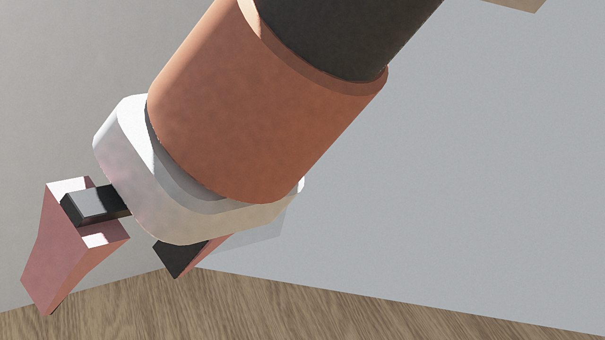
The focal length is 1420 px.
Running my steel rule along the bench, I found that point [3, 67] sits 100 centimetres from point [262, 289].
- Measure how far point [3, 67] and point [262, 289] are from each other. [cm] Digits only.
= 100
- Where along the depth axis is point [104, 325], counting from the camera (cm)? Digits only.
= 290.6
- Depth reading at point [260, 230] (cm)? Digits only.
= 368.3
